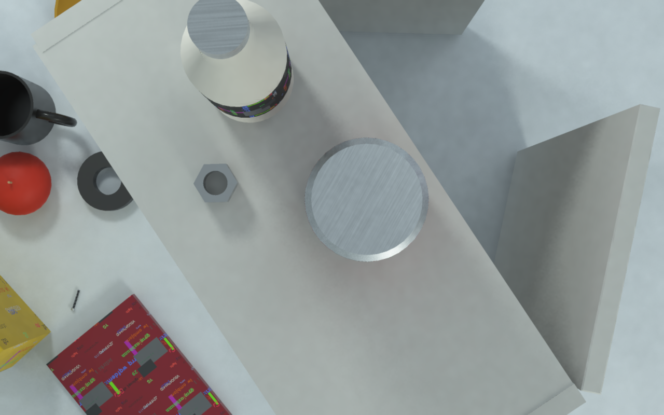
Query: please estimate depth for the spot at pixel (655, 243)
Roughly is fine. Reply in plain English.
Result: Roughly 140 cm from the viewpoint.
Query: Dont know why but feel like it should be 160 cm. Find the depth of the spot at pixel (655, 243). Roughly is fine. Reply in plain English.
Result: Maybe 140 cm.
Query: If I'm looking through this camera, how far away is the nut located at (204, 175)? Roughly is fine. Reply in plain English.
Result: Roughly 82 cm from the viewpoint.
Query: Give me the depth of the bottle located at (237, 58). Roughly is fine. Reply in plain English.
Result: Around 64 cm.
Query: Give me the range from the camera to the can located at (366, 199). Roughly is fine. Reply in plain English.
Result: Roughly 73 cm.
